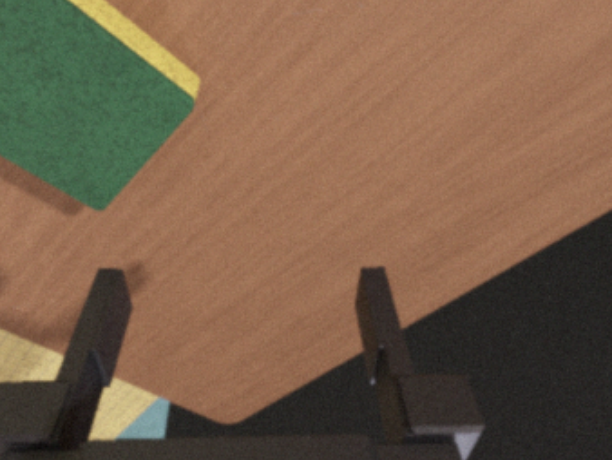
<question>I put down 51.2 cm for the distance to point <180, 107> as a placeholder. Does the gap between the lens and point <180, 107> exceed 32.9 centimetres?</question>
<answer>no</answer>
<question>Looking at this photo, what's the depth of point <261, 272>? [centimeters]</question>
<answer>approx. 27.7 centimetres</answer>
